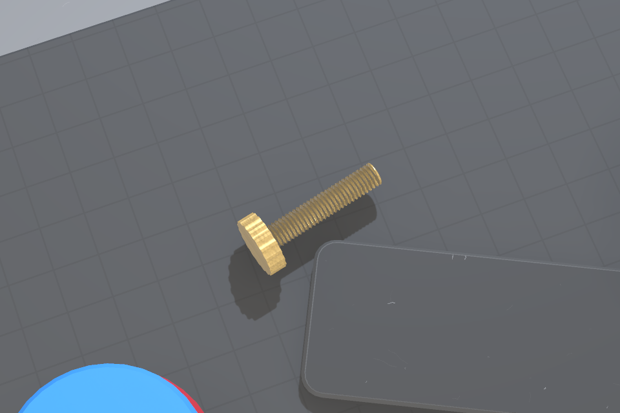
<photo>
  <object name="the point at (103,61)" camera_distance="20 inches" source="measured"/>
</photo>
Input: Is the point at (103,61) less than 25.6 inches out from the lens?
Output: yes
